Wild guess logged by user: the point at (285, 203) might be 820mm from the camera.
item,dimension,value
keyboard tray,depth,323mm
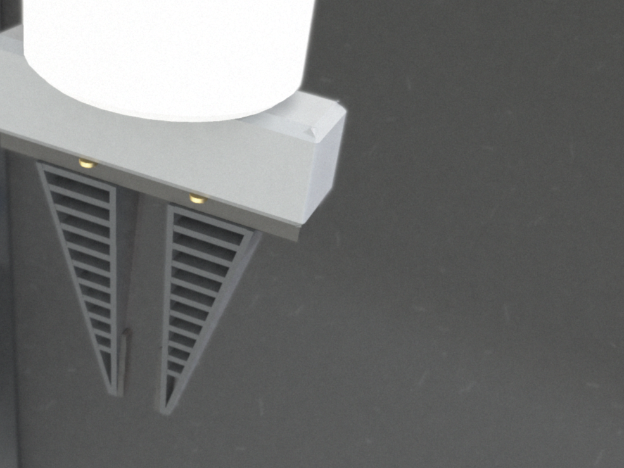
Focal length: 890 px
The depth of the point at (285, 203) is 230mm.
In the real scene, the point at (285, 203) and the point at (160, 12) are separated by 61mm, point to point.
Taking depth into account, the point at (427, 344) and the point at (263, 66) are 1094mm apart.
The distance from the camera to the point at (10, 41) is 238mm.
